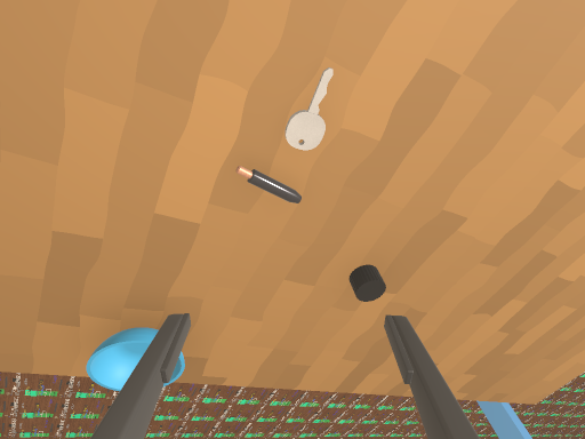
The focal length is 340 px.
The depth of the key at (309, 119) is 22.2 cm.
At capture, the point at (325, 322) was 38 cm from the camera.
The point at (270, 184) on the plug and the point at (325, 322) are 19.8 cm apart.
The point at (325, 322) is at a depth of 38 cm.
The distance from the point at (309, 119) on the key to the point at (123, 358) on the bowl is 29.2 cm.
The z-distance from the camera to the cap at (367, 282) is 32 cm.
